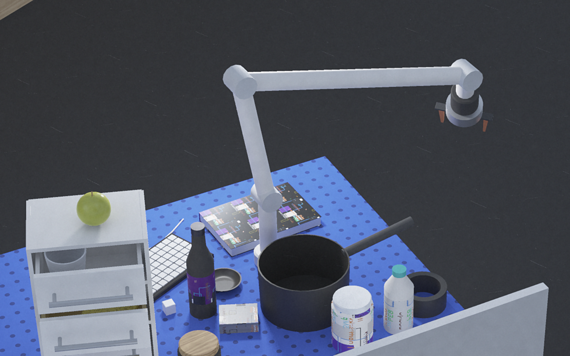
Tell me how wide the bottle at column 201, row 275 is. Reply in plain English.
Something like 0.06 m.
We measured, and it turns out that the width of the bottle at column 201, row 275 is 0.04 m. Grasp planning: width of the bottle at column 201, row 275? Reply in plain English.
It's 0.04 m.
